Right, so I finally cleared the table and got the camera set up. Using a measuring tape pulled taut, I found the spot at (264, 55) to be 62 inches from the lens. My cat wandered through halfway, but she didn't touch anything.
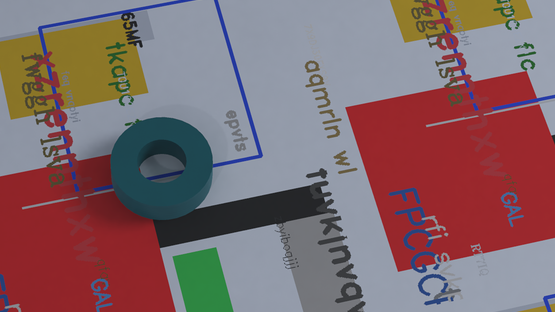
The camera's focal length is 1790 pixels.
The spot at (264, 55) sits 62 inches from the camera.
